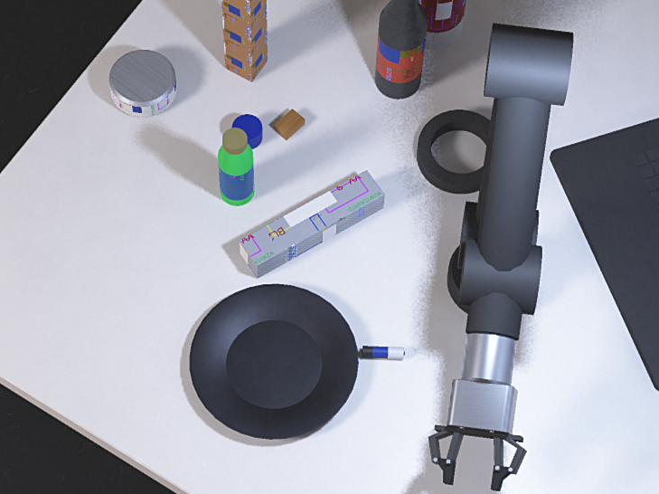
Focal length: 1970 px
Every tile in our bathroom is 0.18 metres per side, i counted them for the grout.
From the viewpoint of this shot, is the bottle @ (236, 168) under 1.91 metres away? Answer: Nope
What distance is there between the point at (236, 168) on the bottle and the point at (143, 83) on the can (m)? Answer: My estimate is 0.21 metres.
